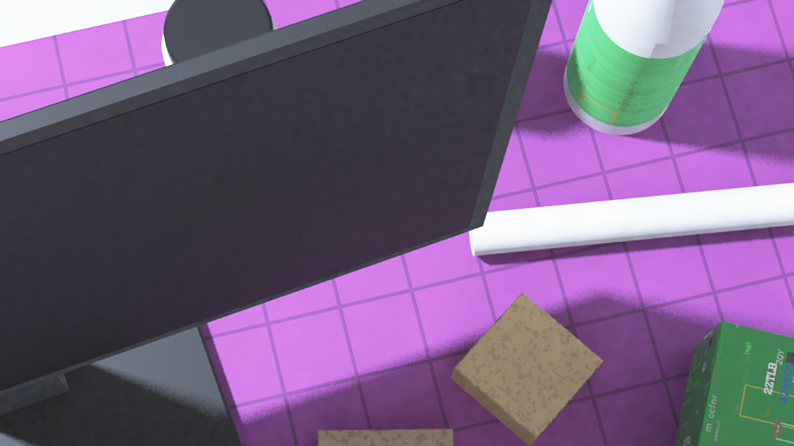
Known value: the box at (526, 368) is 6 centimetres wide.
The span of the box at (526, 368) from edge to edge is 6 centimetres.
